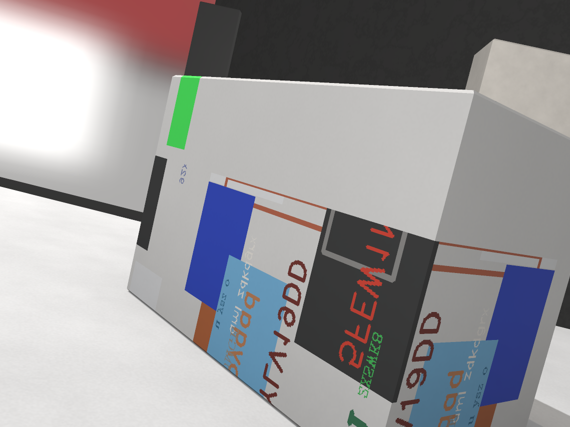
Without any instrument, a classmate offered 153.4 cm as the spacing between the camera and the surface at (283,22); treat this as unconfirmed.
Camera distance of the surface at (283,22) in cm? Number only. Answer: 431.4
